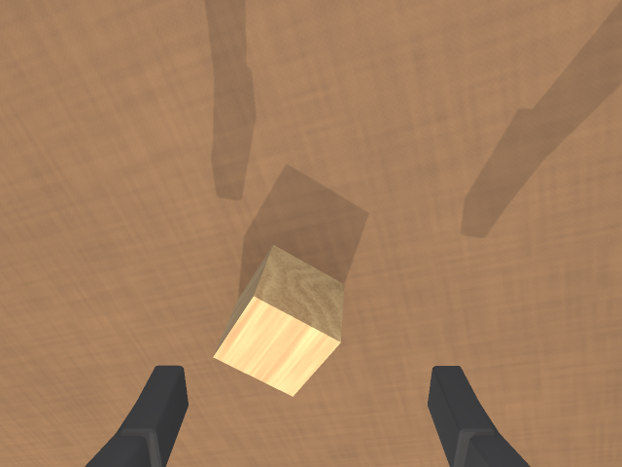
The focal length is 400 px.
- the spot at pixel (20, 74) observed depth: 120 millimetres
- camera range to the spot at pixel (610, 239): 124 millimetres
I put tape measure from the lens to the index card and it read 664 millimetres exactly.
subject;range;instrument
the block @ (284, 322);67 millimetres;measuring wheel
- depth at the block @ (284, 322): 67 millimetres
